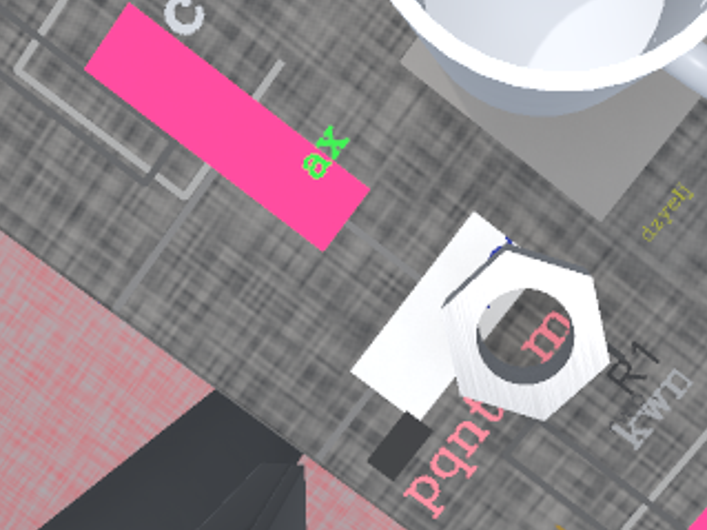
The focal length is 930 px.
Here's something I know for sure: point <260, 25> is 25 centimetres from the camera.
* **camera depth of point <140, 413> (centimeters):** 104.2
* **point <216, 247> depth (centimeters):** 25.9
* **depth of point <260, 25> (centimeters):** 25
